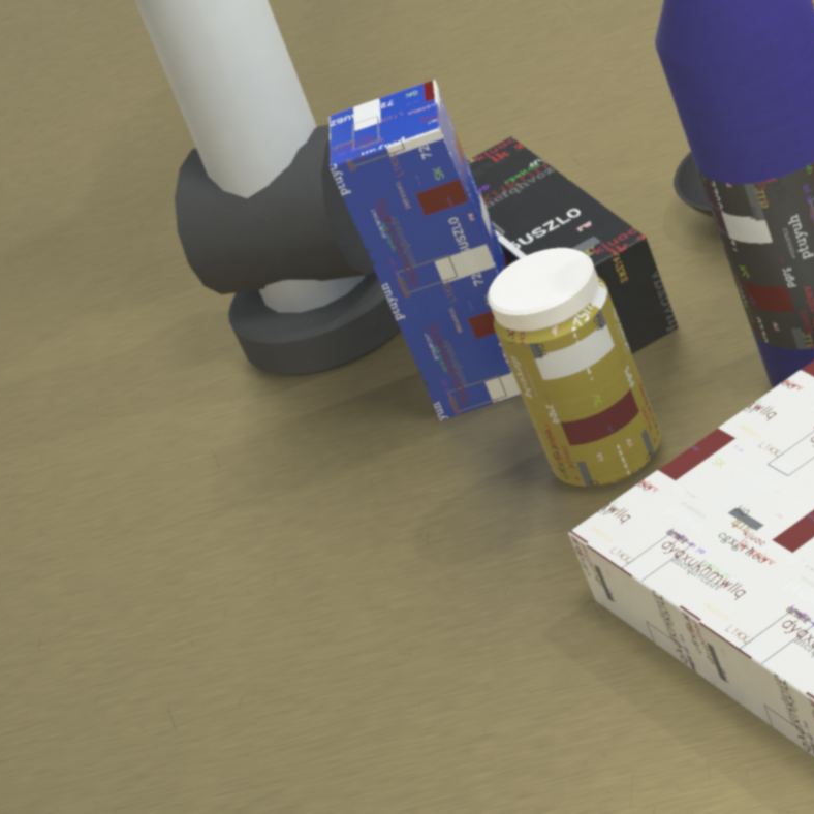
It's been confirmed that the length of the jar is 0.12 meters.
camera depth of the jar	1.17 meters
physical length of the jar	0.12 meters
